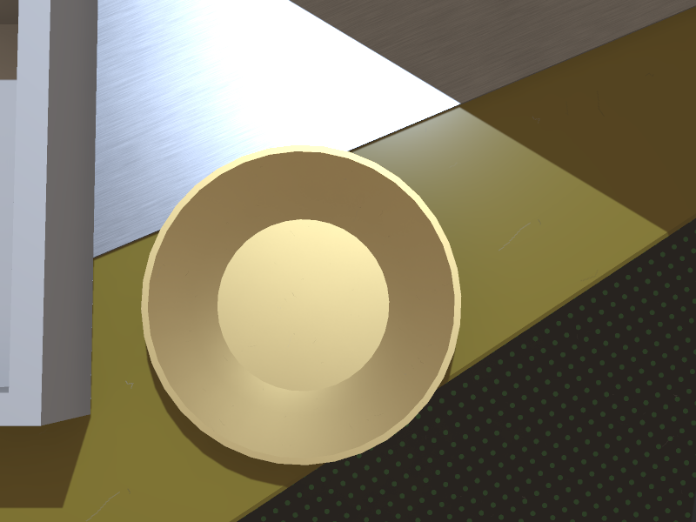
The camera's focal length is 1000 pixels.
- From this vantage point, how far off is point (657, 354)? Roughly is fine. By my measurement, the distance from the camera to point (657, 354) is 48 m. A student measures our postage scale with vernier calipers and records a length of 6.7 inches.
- Roughly 48 inches. The 48 m figure must have the wrong number or unit.
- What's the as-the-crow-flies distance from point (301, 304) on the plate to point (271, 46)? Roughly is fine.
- About 5 inches
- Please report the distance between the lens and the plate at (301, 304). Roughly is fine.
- About 19 inches
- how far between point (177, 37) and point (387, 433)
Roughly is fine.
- About 8 inches
